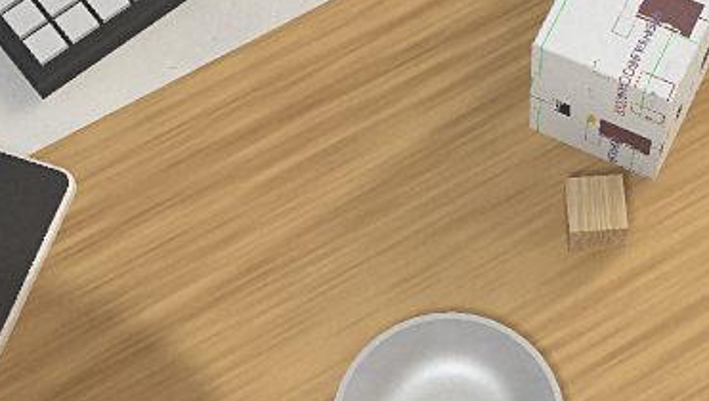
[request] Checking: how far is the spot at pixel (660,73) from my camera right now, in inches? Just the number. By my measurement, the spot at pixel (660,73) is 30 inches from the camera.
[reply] 30
